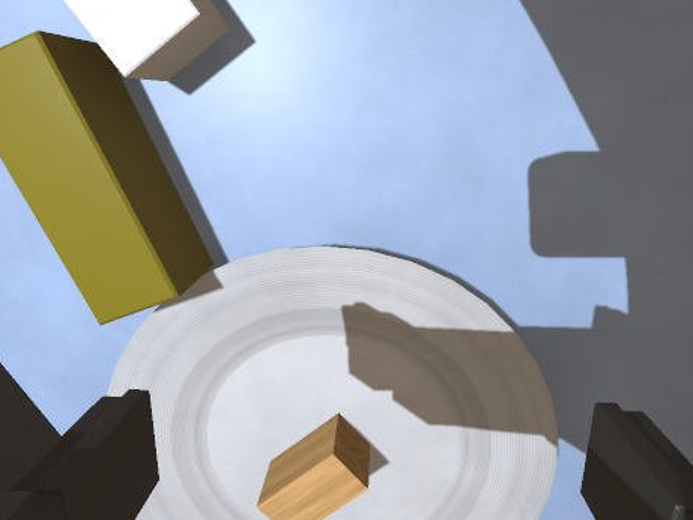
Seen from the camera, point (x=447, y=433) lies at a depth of 283 mm.
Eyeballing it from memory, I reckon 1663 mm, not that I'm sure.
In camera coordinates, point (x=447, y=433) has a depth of 283 mm.
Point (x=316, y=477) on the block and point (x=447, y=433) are 82 mm apart.
